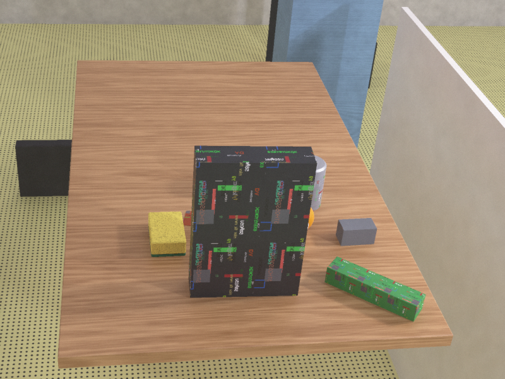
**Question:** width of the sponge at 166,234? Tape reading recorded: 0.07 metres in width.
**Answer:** 0.07 metres

